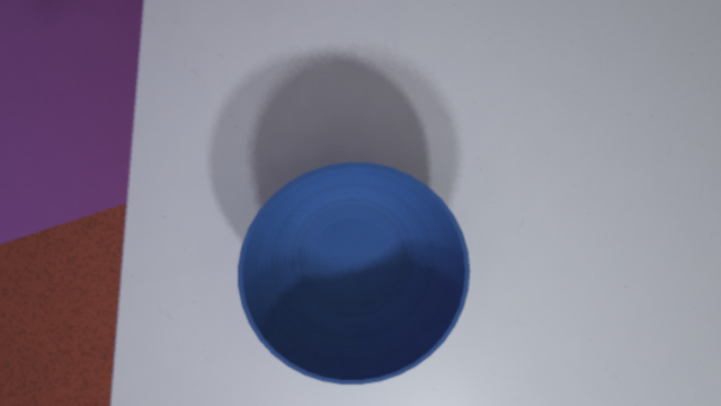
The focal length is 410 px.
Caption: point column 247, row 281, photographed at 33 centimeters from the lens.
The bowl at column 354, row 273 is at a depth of 38.8 centimeters.
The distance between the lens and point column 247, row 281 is 33 centimeters.
